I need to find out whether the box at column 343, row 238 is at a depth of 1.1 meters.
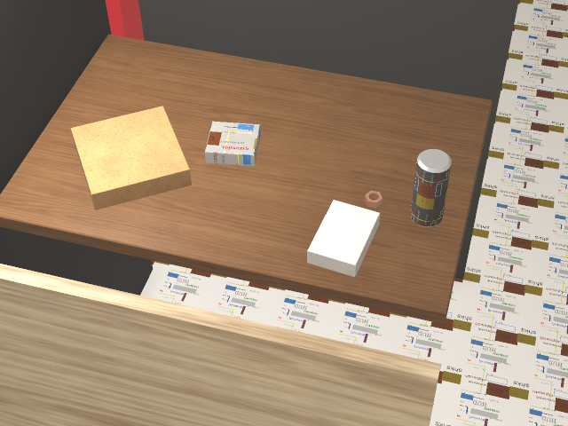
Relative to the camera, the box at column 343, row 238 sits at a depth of 1.52 meters.
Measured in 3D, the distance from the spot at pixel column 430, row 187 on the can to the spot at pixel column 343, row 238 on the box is 0.16 meters.
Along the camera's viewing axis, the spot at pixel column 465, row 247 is 2.38 meters out.
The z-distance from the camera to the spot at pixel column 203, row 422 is 1.21 meters.
